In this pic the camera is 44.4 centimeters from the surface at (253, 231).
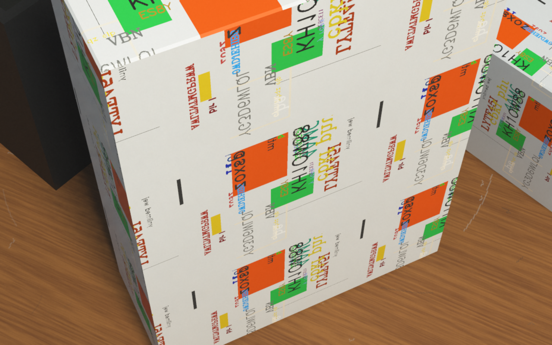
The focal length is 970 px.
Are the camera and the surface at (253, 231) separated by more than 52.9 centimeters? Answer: no
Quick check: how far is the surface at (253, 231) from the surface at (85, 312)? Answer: 13.9 centimeters
